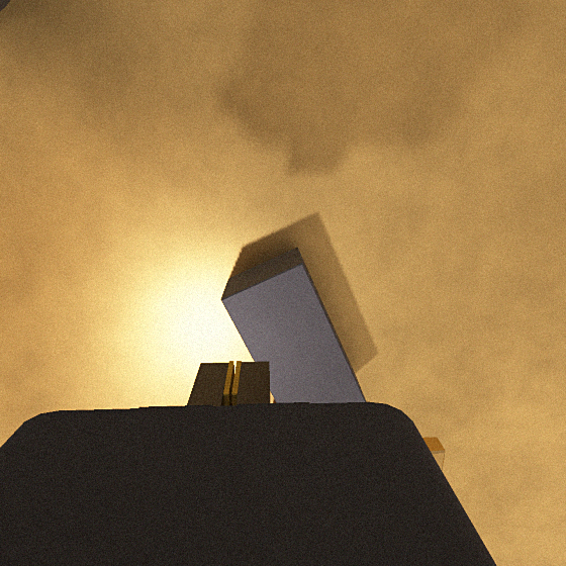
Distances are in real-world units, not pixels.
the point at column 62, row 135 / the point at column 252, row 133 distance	0.12 meters
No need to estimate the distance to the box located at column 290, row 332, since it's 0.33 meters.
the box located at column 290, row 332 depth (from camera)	0.33 meters
